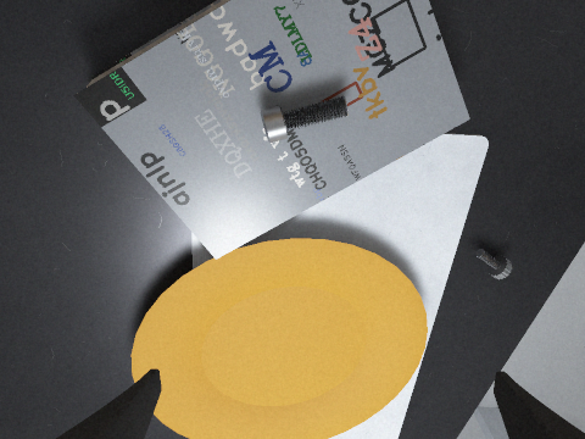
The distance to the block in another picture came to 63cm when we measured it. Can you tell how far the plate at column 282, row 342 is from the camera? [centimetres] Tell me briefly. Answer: Estimated at 40.7cm.
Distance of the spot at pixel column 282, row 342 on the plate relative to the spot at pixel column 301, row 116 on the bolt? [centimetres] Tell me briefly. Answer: Estimated: 21.6cm.
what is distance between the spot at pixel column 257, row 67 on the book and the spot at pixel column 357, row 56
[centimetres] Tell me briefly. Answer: Roughly 5.5cm.
